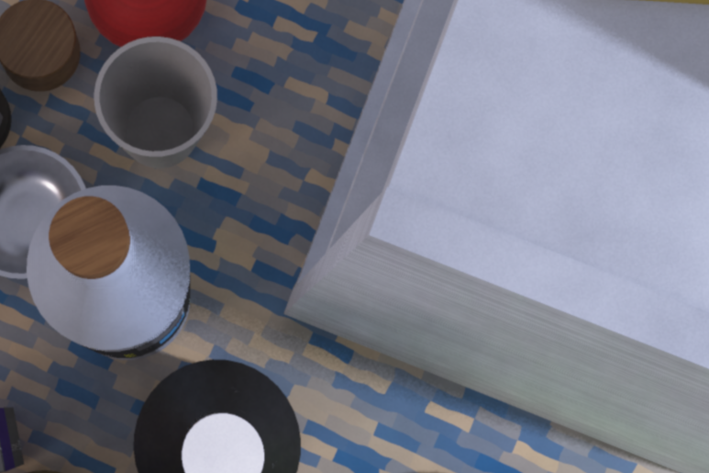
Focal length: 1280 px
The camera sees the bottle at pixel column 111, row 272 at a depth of 49.3 centimeters.
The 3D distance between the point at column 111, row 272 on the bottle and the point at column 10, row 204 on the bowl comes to 30.3 centimeters.
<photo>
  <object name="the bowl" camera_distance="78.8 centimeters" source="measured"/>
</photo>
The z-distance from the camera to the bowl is 78.8 centimeters.
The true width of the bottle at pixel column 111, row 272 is 7.4 centimeters.
